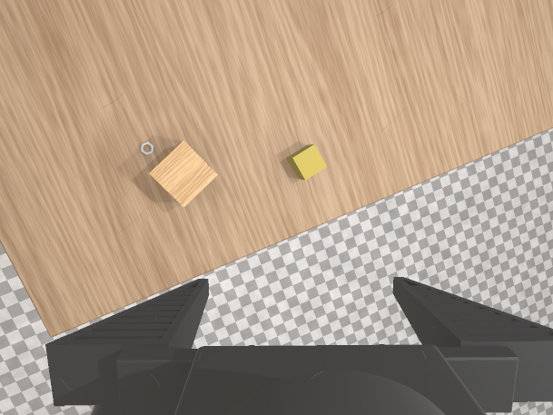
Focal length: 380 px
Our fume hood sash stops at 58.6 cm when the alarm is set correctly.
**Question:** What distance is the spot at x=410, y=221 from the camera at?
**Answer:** 131.1 cm

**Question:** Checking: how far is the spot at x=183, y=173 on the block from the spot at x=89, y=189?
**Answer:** 11.5 cm

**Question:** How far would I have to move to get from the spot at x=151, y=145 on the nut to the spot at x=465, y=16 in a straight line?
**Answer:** 42.2 cm

